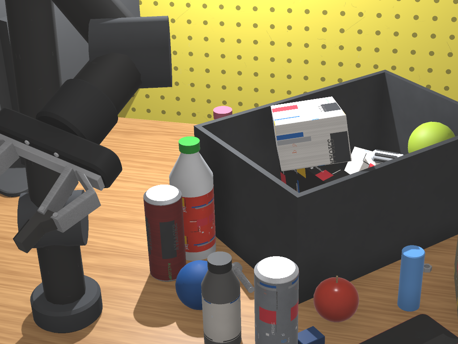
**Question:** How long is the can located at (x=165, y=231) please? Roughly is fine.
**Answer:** 0.14 m

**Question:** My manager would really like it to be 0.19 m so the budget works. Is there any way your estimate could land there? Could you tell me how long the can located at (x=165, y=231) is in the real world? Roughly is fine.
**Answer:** 0.14 m

